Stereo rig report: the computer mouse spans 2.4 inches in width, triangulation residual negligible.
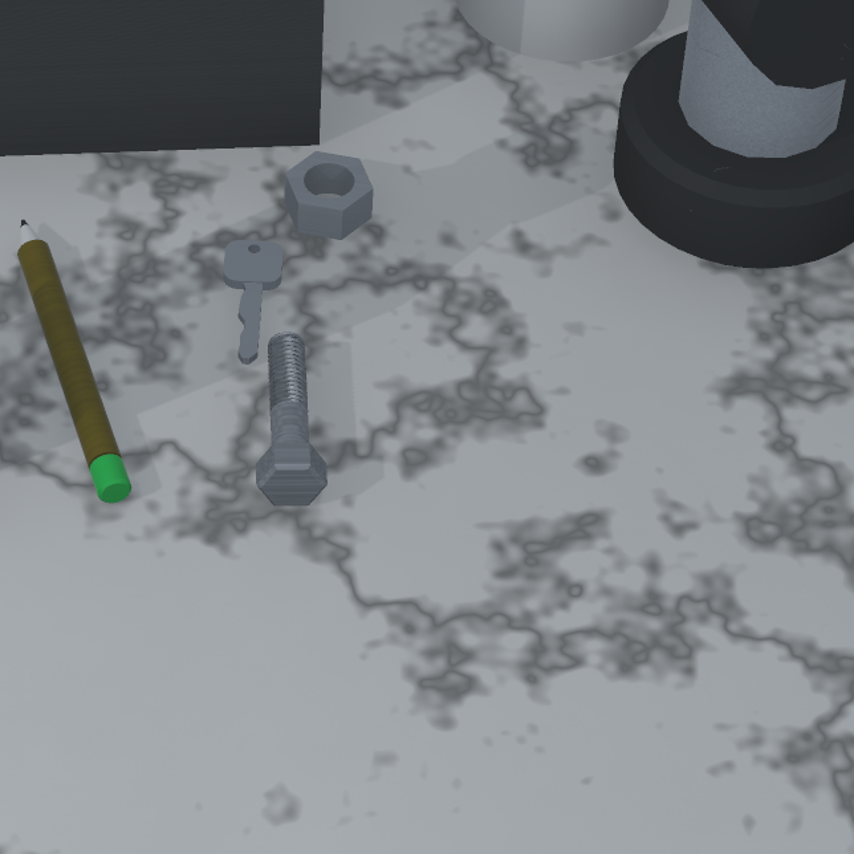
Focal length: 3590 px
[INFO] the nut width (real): 1.1 inches
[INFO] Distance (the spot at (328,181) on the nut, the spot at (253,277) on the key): 2 inches
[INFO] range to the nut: 46.7 inches
